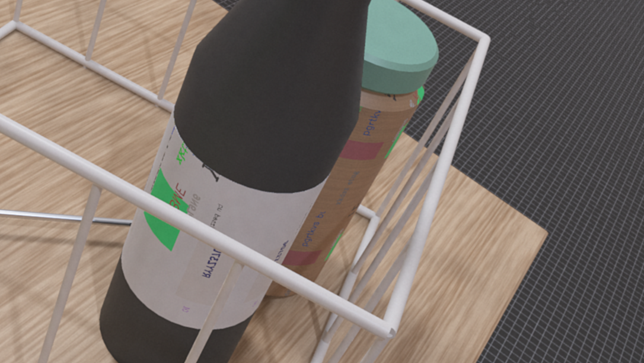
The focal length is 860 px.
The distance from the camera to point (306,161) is 280 millimeters.
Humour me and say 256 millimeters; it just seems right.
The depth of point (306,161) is 280 millimeters.
